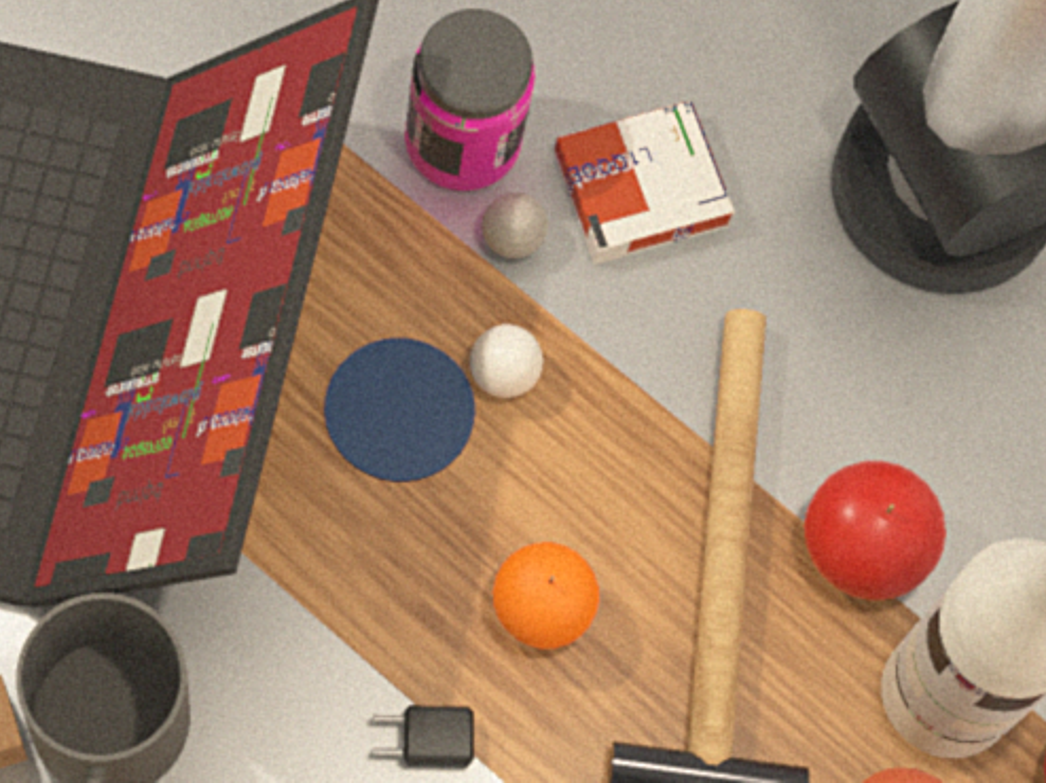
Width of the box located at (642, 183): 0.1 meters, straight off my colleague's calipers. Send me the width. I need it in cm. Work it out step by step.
Actual size = 10.0 cm, as given
No estimate is needed, so the answer is 10.0 cm.
